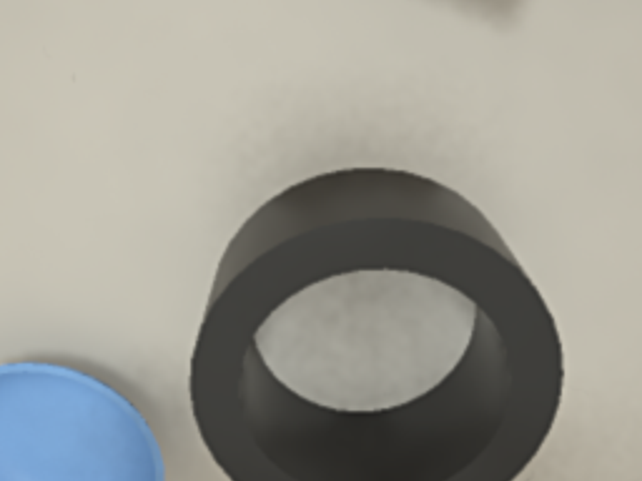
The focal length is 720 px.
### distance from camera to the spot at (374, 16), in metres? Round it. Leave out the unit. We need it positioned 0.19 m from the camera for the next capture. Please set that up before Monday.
0.21

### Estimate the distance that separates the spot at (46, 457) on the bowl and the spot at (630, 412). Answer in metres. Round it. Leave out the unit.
0.22

